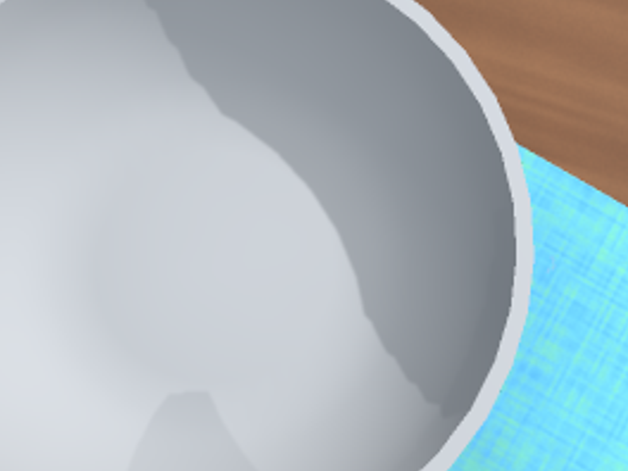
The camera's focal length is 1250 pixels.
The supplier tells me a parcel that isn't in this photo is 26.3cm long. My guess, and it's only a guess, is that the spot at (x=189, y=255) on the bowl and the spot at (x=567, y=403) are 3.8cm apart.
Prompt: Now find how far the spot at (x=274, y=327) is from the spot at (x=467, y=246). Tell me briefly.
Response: Around 3.9cm.

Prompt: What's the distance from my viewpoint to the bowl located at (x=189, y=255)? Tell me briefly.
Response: Roughly 23.7cm.

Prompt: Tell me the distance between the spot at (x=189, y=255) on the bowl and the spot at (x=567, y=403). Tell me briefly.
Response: Around 7.6cm, point to point.

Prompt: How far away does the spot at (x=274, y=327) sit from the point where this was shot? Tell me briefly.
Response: Somewhere near 23.4cm.

